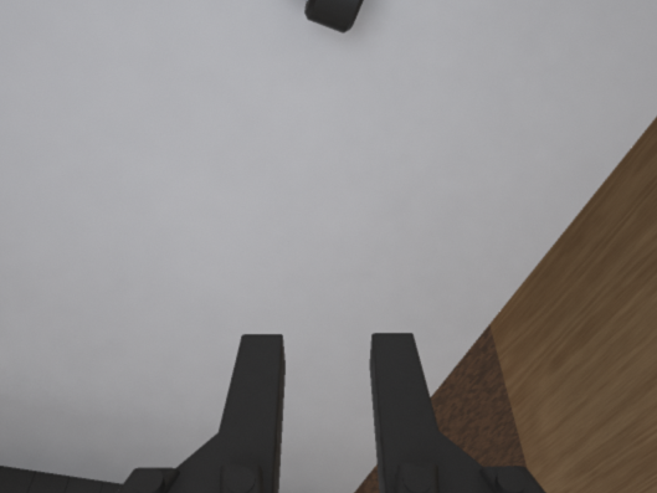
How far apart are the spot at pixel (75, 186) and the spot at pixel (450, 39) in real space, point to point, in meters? 0.241 m.
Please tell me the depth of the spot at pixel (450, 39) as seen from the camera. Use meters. 0.299 m.
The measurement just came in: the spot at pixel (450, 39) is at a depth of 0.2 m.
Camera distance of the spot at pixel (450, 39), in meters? 0.2 m.
